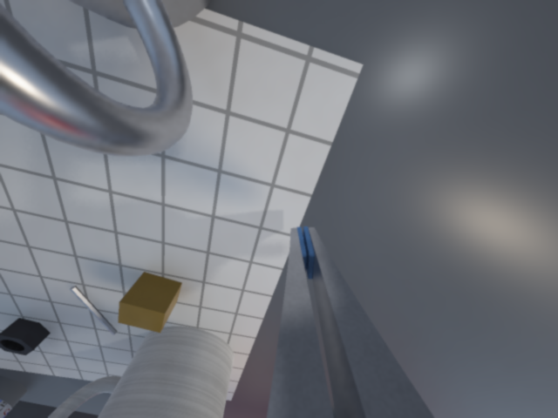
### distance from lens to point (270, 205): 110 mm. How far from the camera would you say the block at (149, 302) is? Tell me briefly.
The range from the camera to the block at (149, 302) is 121 mm.

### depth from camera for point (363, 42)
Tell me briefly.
The range from the camera to point (363, 42) is 77 mm.

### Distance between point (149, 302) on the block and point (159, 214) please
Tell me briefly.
Going straight from point (149, 302) on the block to point (159, 214) covers 55 mm.

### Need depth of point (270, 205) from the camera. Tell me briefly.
The camera sees point (270, 205) at a depth of 110 mm.

